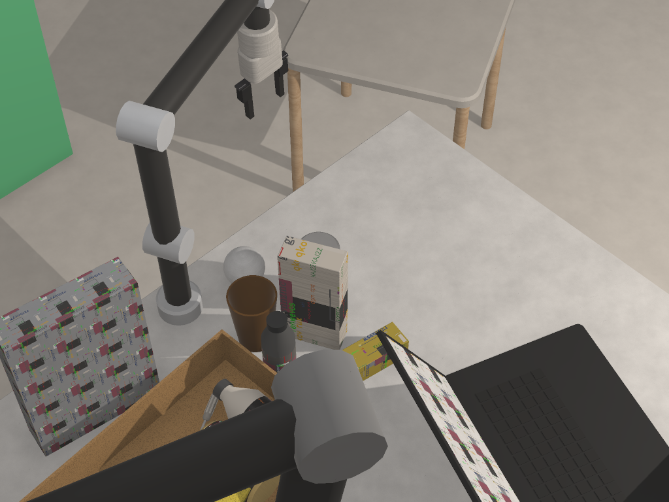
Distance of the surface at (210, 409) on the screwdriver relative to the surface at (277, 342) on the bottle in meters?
Around 0.15 meters.
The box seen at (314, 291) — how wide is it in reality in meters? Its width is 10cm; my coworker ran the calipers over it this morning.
0.1 meters wide.
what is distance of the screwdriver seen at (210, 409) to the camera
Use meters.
The camera is 1.73 meters from the screwdriver seen at (210, 409).
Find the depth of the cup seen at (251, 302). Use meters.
1.8 meters from the camera.
